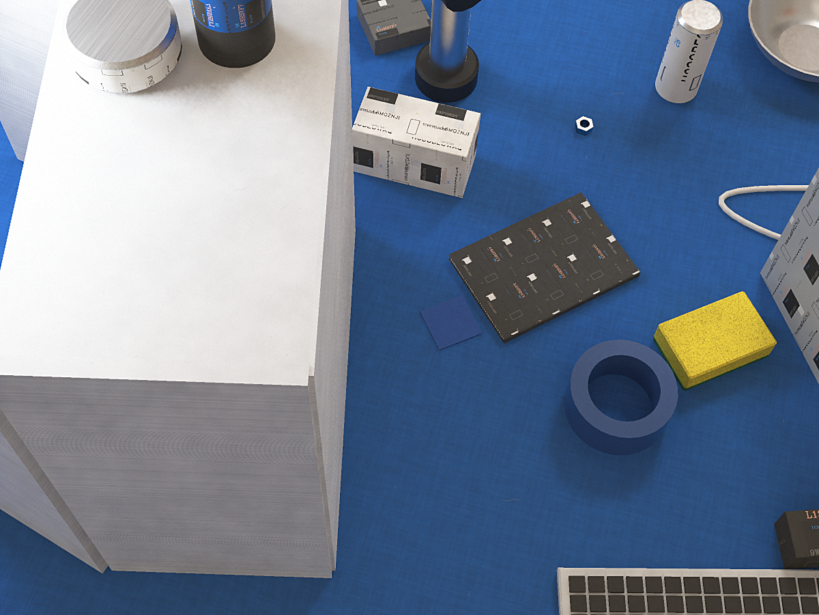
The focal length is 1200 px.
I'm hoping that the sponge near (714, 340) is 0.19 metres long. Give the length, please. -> Approx. 0.11 metres.
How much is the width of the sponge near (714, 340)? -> Approx. 0.08 metres.
